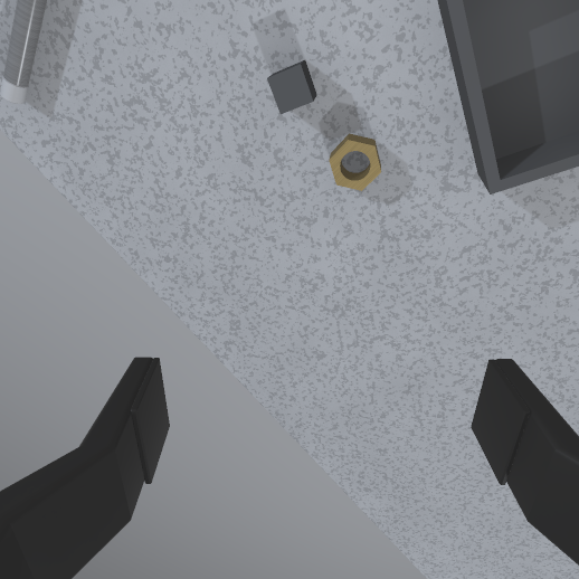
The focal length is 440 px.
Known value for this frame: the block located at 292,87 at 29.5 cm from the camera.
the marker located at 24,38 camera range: 31.3 cm.
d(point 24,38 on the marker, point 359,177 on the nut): 25.8 cm.
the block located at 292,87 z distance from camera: 29.5 cm.
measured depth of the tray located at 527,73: 28.8 cm.
